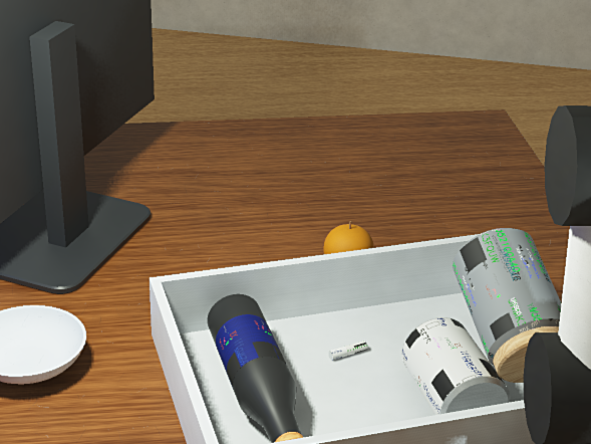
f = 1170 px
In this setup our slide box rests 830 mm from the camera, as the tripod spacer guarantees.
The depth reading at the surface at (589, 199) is 852 mm.
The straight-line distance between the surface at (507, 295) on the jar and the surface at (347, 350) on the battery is 210 mm.
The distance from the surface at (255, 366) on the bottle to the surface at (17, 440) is 244 mm.
